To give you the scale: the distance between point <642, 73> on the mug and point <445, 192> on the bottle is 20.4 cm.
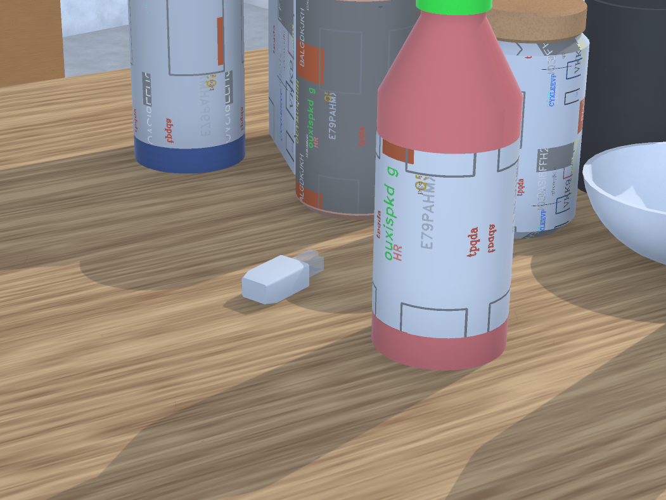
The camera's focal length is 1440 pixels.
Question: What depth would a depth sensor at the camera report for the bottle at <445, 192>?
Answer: 50.8 cm

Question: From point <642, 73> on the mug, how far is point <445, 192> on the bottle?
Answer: 20.4 cm

